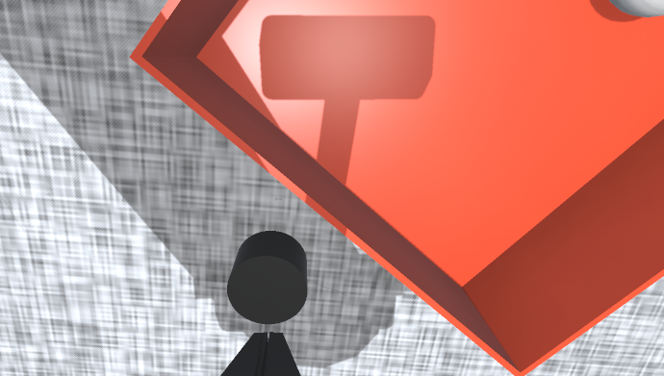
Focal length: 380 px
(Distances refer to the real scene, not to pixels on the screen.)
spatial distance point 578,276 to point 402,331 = 10 cm
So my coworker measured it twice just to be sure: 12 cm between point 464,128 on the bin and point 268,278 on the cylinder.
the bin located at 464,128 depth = 18.9 cm
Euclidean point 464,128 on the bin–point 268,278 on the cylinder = 12 cm
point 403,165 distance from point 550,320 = 9.3 cm
